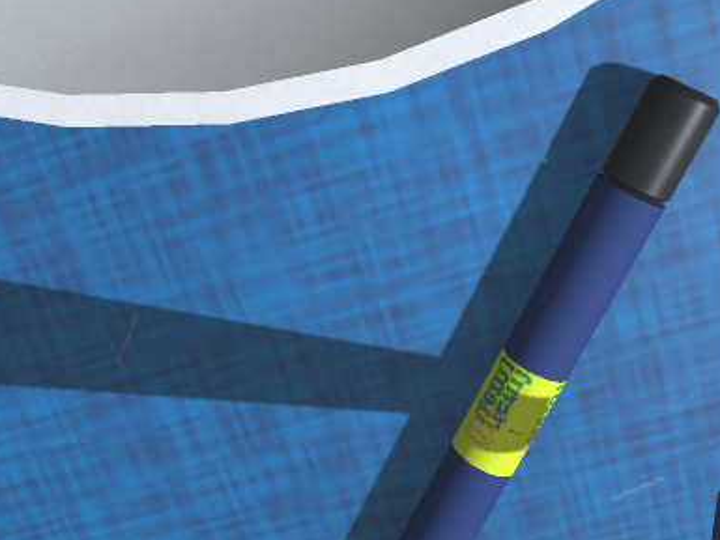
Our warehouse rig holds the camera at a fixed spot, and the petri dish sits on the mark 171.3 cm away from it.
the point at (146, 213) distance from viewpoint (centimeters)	13.8
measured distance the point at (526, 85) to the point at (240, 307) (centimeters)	4.8
